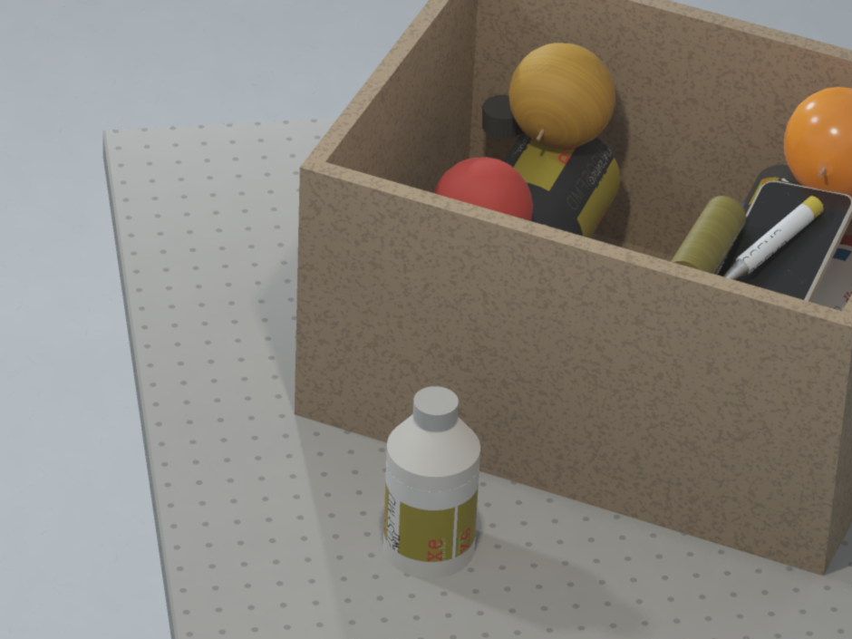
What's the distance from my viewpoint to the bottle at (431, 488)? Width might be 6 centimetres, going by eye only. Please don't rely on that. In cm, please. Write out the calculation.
Real size ~ 6.2 cm
Opposite edges: (385, 479), (477, 484)
Size in the image = sqrt((477 - 385)**2 + (484 - 479)**2) = 92 px
Focal length ~ 4360 px
Depth = focal length * real size / size in the image = 4360 * 6.2 / 92 = 293.8 cm
